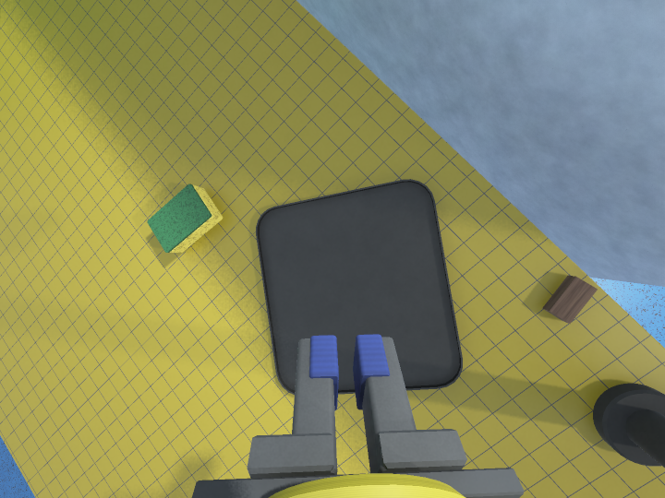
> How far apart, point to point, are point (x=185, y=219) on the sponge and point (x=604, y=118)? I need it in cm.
The distance is about 73.6 cm.
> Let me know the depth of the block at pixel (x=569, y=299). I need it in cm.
I'd say 35.4 cm.
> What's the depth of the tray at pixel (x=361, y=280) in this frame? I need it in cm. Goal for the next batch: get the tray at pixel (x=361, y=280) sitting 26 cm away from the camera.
42.5 cm, roughly.
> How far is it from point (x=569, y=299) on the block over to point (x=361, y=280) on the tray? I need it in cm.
approx 26.3 cm
